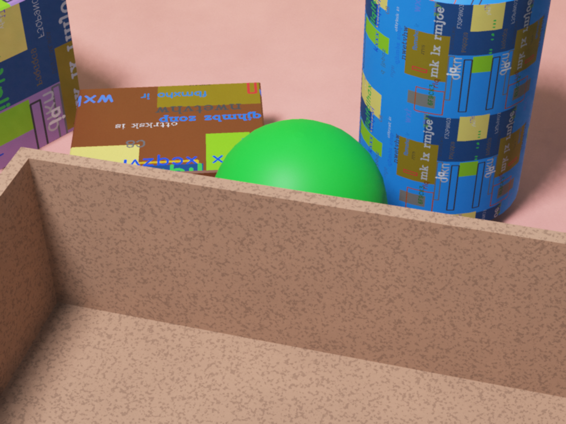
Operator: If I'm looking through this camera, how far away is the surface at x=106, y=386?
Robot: The z-distance from the camera to the surface at x=106, y=386 is 390 millimeters.
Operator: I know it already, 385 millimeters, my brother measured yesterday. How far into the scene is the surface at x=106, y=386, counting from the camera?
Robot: The depth of the surface at x=106, y=386 is 385 millimeters.
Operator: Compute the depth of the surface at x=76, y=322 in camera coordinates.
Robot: The z-distance from the camera to the surface at x=76, y=322 is 410 millimeters.
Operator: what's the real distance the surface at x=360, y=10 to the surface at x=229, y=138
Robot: The Euclidean distance from the surface at x=360, y=10 to the surface at x=229, y=138 measures 181 millimeters.
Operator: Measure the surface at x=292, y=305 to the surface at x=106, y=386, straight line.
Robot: In the real scene, the surface at x=292, y=305 and the surface at x=106, y=386 are separated by 74 millimeters, point to point.
